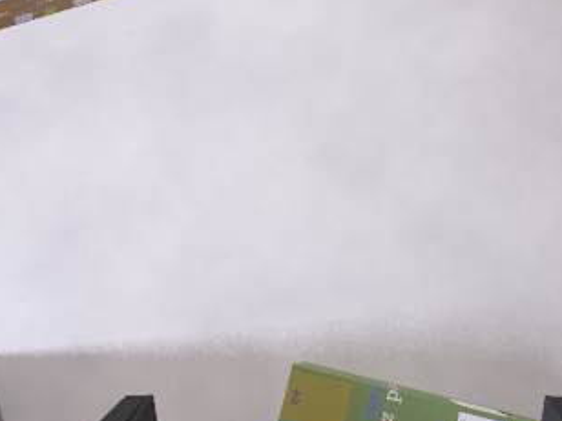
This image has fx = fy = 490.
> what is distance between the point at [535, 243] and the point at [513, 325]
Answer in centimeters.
3.9
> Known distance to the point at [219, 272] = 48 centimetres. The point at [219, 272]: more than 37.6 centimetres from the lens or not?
Yes.
